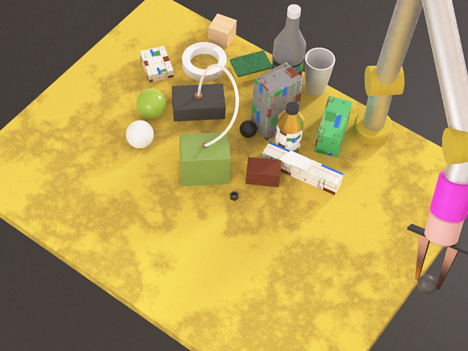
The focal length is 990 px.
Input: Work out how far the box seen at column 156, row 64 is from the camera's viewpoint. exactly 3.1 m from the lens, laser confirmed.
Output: You said it's 3.1 m.
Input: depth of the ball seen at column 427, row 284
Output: The camera is 2.45 m from the ball seen at column 427, row 284.
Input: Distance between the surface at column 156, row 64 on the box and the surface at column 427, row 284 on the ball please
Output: It comes to 1.13 m.
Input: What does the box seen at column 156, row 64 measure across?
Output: 0.08 m
